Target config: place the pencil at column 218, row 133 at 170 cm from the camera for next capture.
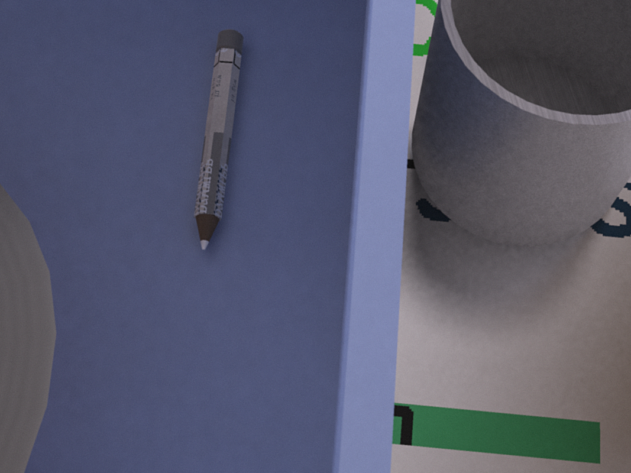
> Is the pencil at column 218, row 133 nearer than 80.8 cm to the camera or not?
Yes.
